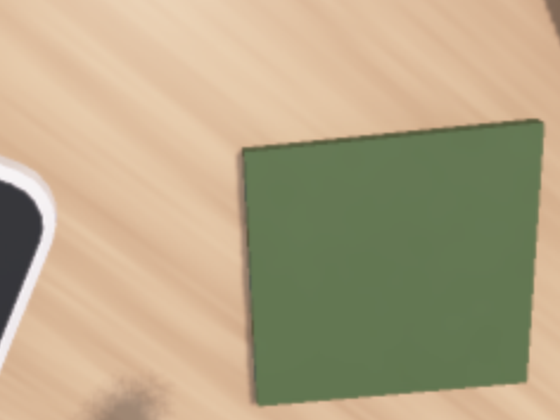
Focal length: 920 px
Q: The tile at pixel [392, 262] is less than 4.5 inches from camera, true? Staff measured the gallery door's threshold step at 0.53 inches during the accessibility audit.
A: no
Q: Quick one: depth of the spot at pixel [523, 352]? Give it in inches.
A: about 7.5 inches
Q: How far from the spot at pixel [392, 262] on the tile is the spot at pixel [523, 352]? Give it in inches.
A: about 1.3 inches
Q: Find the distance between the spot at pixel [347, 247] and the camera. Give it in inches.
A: about 6.9 inches
